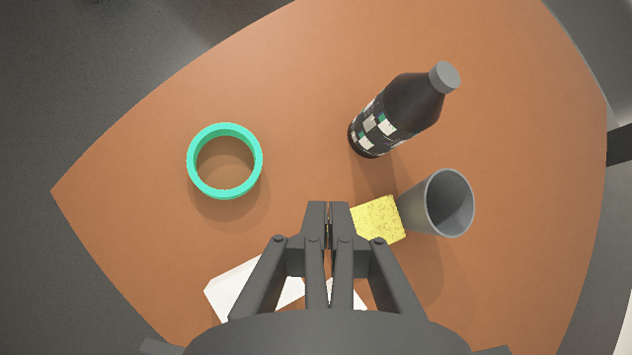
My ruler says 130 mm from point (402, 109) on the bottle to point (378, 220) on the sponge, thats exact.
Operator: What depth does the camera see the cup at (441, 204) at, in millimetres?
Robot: 344mm.
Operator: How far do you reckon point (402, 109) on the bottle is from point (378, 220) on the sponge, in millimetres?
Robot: 130mm.
